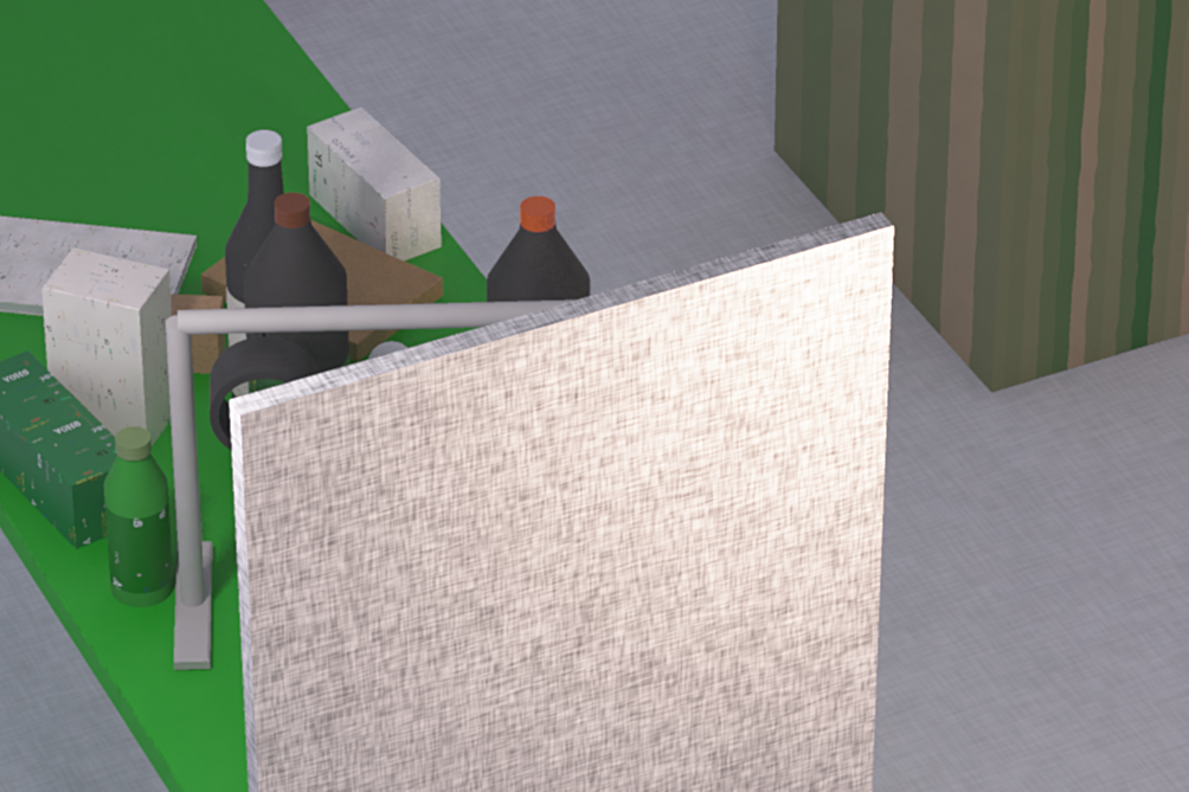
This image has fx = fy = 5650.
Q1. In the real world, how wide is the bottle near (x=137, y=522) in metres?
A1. about 0.05 meters

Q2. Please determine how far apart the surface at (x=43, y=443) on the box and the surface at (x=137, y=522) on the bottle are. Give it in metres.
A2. about 0.17 meters

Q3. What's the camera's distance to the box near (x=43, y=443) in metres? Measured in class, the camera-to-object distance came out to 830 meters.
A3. I think there's been a mix-up: it looks like 4.89 meters, not 830 meters.

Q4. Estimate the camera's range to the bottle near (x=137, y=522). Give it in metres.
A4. about 4.76 meters

